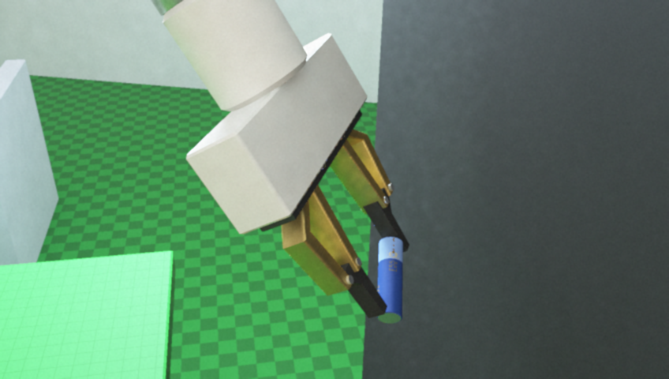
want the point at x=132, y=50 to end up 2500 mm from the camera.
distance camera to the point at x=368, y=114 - 2900 mm
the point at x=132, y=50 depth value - 3074 mm
